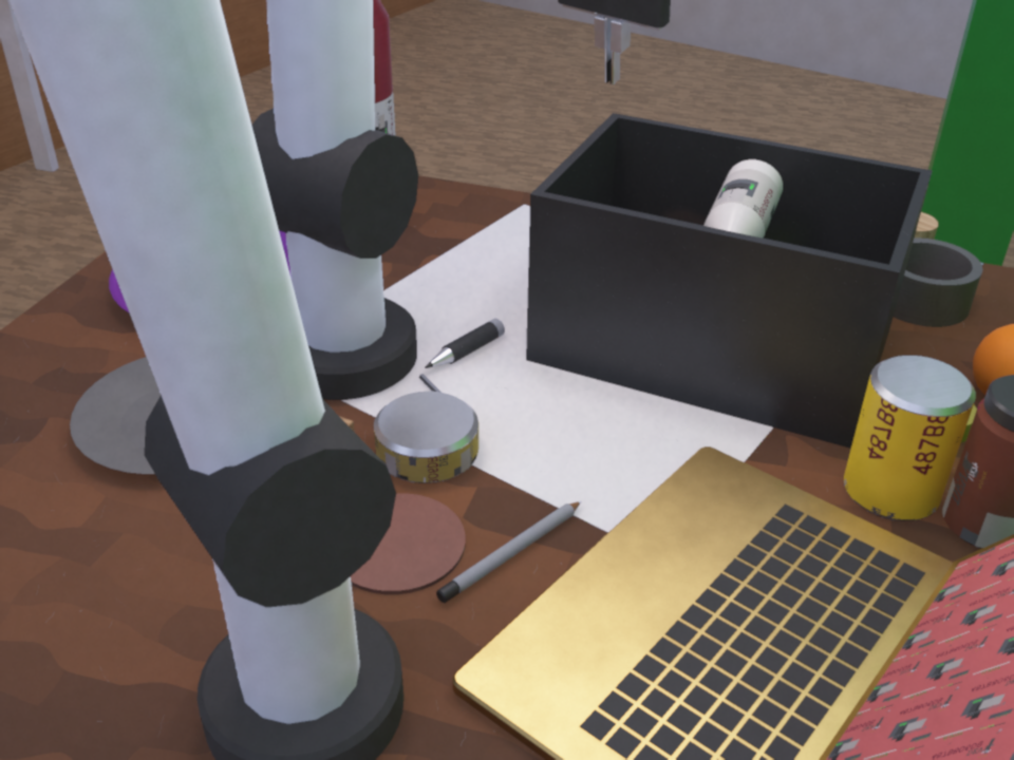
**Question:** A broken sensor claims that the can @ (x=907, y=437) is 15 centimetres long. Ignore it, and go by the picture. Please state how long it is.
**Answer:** 12.6 centimetres

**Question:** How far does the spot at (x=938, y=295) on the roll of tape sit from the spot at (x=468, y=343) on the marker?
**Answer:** 45.7 centimetres

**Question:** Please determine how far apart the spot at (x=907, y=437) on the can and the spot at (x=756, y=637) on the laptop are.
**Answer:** 19 centimetres

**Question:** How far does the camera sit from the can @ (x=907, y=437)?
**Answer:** 76.3 centimetres

